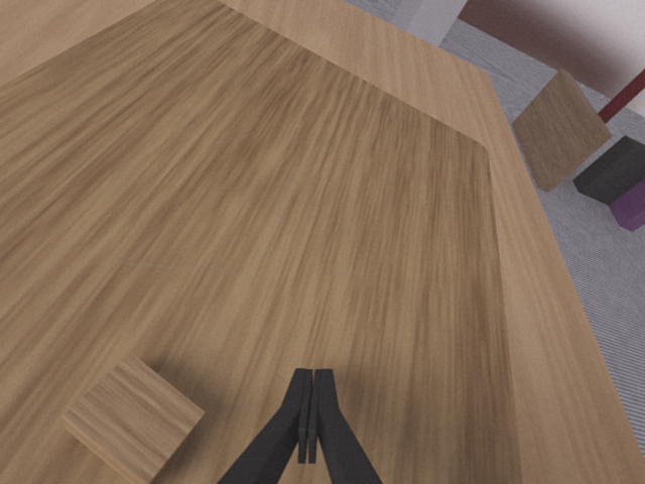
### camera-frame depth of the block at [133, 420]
12.1cm

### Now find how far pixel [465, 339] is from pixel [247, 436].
12.2cm

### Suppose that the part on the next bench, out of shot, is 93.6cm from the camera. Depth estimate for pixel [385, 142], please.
29.9cm

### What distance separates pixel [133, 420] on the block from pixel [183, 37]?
24.8cm

